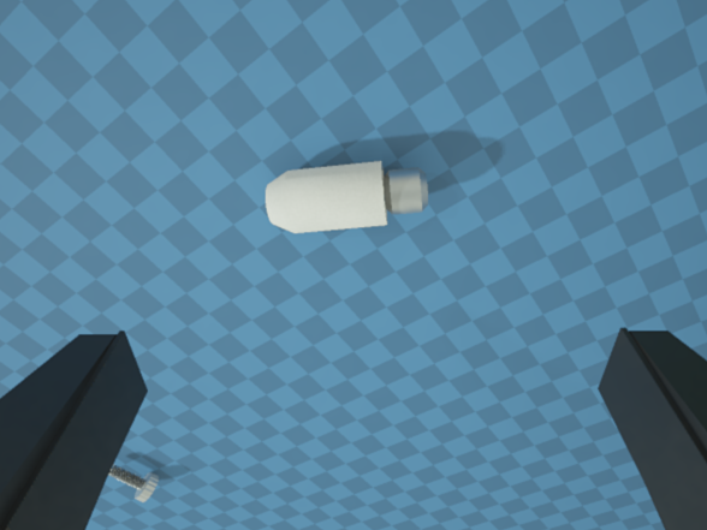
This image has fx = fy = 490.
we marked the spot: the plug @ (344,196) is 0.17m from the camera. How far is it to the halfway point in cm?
8.5 cm
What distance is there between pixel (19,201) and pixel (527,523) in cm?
33.8 cm
